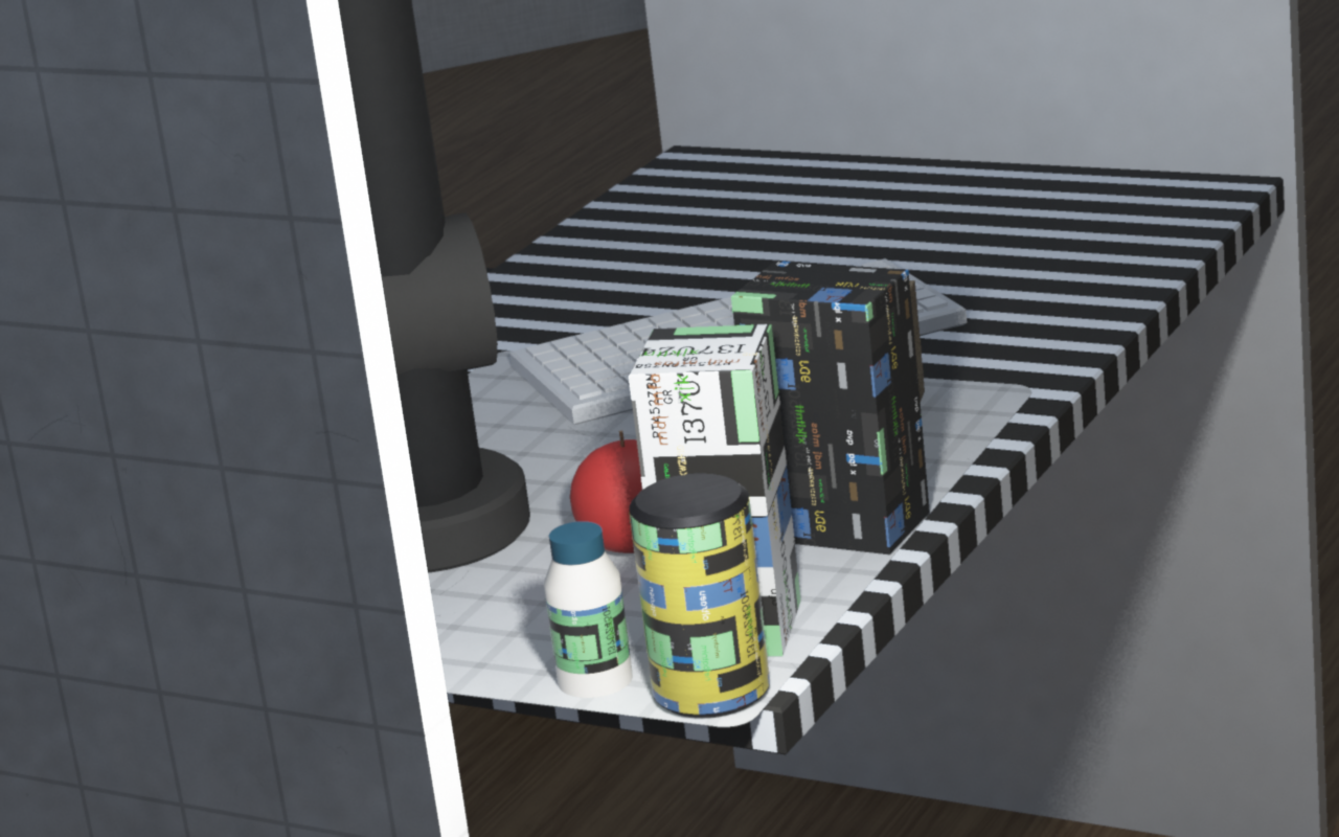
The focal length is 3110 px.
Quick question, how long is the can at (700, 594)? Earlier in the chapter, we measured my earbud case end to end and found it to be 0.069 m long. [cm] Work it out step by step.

Depth ≈ 170.7 cm
Edge pixels: (685, 474), (713, 717)
Span in the image = √((713 - 685)² + (717 - 474)²) = 245 px
Actual span = depth × span in the image / focal length = 170.7 × 245 / 3110 = 13.4 cm
